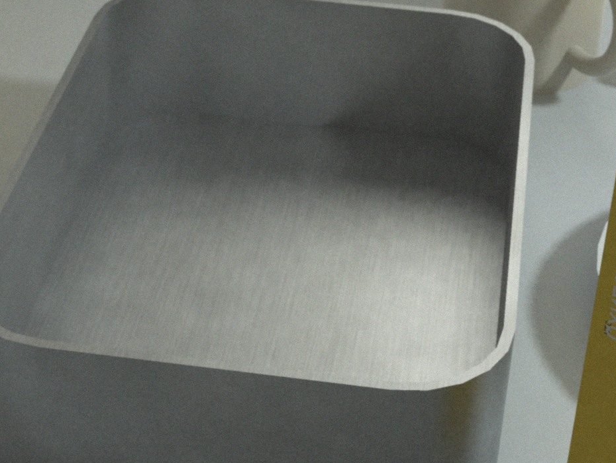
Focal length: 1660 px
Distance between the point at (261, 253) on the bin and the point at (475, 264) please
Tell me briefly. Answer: I'd say 9 centimetres.
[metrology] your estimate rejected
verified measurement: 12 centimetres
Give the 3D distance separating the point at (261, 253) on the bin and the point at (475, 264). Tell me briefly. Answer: I get 12 centimetres.
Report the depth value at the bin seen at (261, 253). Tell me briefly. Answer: 93 centimetres from the camera.
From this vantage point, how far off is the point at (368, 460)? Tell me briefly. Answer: The depth is 73 centimetres.
